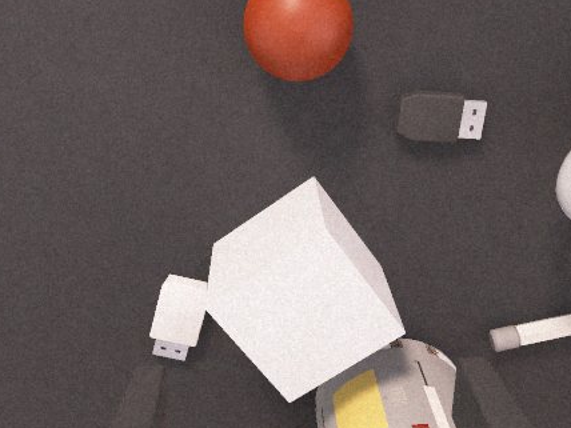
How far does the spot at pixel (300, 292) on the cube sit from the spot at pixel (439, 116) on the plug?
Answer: Straight-line distance, the spot at pixel (439, 116) on the plug to the spot at pixel (300, 292) on the cube: 3 in.
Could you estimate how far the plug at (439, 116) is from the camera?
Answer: The distance from the camera to the plug at (439, 116) is 10 in.
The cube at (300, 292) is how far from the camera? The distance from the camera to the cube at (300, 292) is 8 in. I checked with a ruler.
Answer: The cube at (300, 292) has a depth from the camera of 8 in.
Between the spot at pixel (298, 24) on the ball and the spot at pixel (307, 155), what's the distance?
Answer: A string stretched from the spot at pixel (298, 24) on the ball to the spot at pixel (307, 155) would measure 2 in.
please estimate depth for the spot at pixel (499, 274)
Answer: The camera sees the spot at pixel (499, 274) at a depth of 10 in.
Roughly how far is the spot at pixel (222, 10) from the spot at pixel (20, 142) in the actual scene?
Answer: Measured point to point, the spot at pixel (222, 10) and the spot at pixel (20, 142) are 3 in apart.
